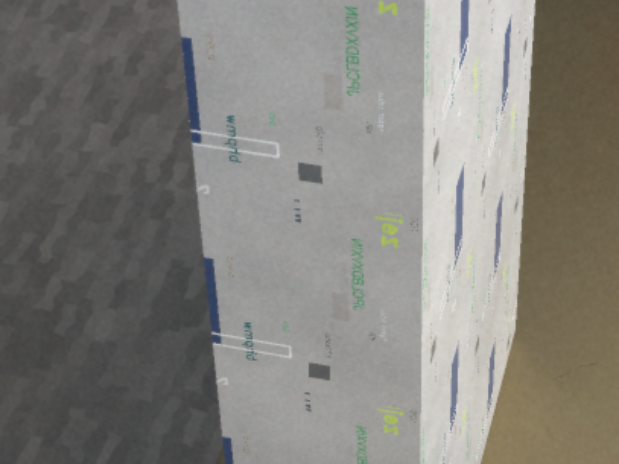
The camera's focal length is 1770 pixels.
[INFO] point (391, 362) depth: 48.8 cm
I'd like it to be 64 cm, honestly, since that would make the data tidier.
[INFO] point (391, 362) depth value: 48.8 cm
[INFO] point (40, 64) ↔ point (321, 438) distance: 195.2 cm
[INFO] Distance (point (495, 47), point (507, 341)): 19.7 cm
